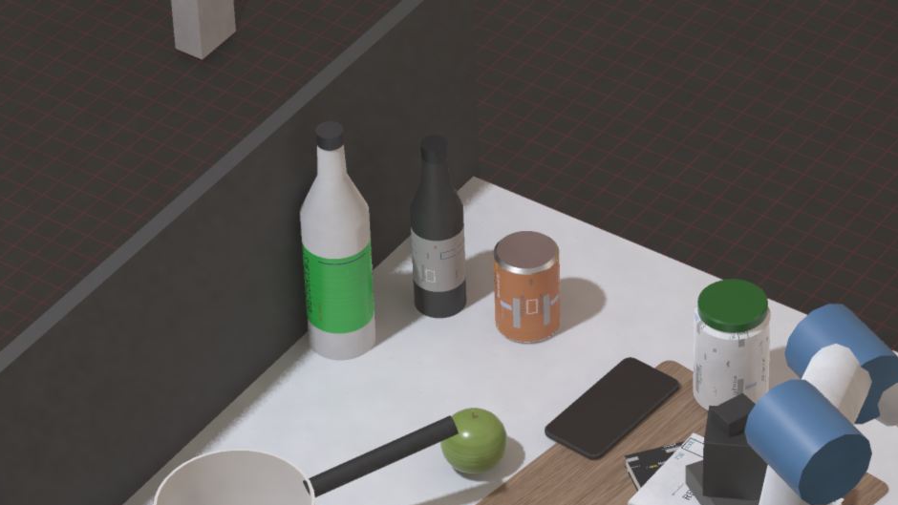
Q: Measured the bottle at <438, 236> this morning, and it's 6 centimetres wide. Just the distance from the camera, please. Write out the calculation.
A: Physical size ≈ 6.0 cm (given)
Endpoints: (410, 227), (463, 225)
Size in pixels = √((463 - 410)² + (227 - 225)²) = 53 px
Focal length ≈ 4100 px
Distance = focal length × physical size / size in pixels = 4100 × 6.0 / 53 = 464.2 cm
